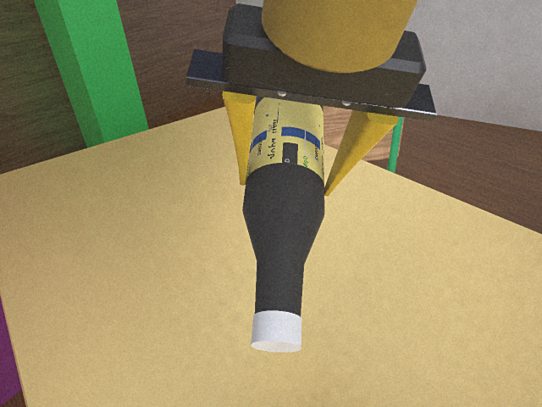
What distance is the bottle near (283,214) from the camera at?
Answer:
241 mm
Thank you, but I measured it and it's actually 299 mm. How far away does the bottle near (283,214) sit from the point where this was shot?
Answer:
299 mm
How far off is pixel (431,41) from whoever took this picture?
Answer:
3410 mm
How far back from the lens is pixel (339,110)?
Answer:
1430 mm
